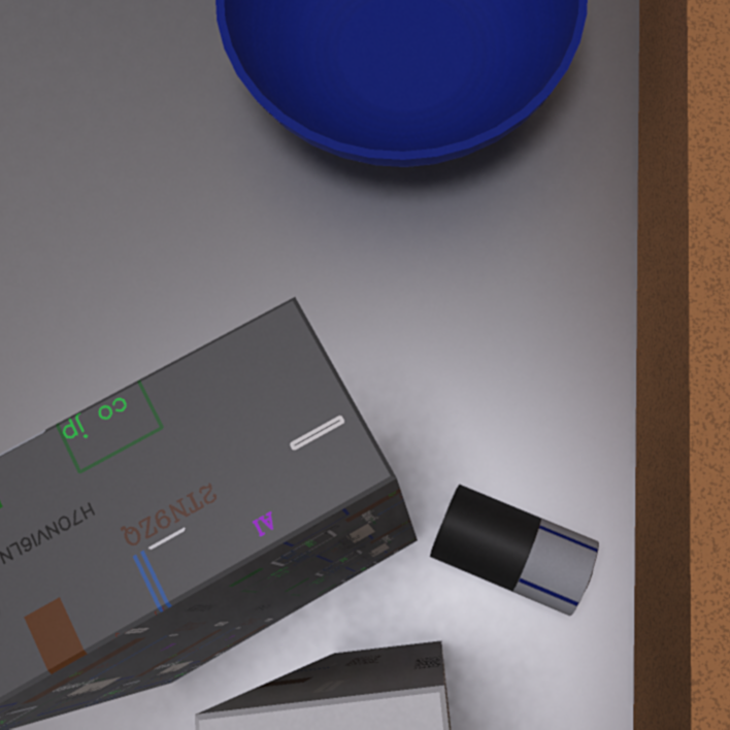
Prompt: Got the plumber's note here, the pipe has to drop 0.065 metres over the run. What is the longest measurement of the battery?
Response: Somewhere around 0.05 metres.

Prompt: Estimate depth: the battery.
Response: The camera is 0.3 metres from the battery.

